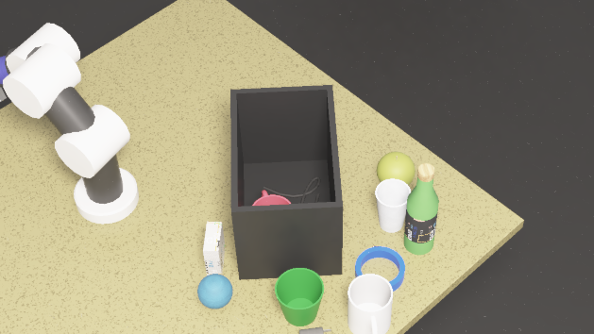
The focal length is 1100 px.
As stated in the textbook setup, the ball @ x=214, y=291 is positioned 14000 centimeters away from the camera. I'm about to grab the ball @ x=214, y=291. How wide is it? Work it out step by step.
14000 centimeters can't be right, so I'll go by the picture.
Depth: about 205.0 cm
Edges: (203, 303), (227, 279)
Span in pixels = sqrt((227 - 203)^2 + (303 - 279)^2) = 34 px
Physical span = depth * span in pixels / focal length = 205.0 * 34 / 1100 = 6.3 cm
